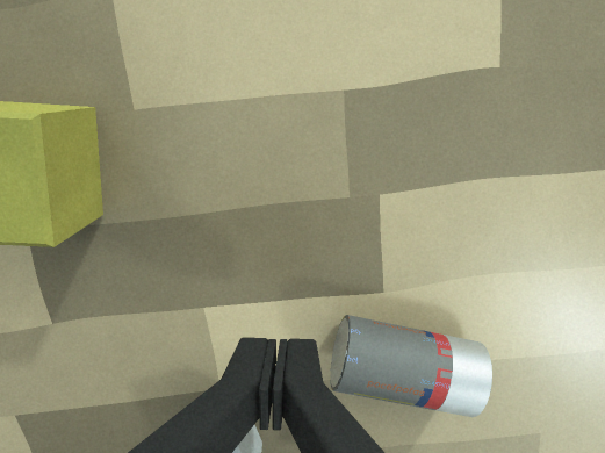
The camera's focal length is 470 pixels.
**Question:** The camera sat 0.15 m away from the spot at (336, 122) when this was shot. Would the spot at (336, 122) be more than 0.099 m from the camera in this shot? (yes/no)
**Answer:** yes

